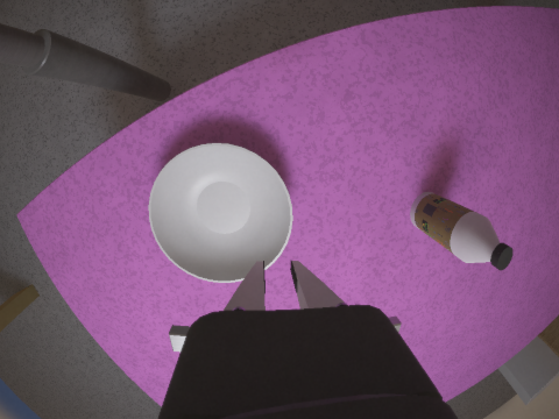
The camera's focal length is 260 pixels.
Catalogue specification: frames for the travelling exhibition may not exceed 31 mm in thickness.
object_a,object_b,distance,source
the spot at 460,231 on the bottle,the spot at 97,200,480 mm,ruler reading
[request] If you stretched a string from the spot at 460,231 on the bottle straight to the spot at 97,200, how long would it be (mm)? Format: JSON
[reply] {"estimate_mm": 480}
